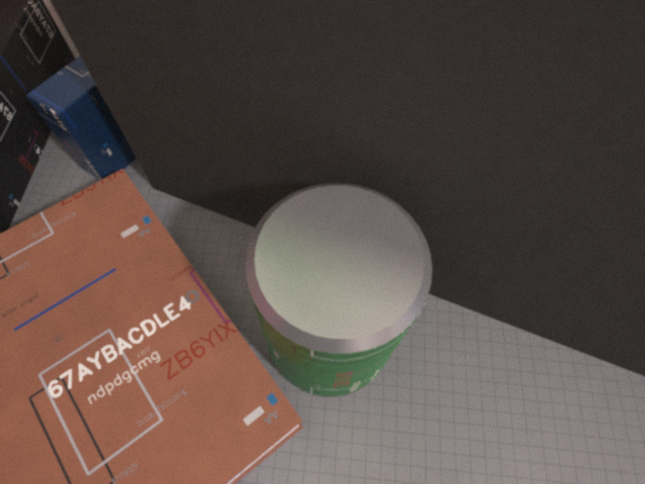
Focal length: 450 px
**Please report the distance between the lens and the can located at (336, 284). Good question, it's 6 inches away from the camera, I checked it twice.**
6 inches.

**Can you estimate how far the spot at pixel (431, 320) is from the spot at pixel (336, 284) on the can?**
Approximately 5 inches.

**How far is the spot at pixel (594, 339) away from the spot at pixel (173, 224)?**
Approximately 10 inches.

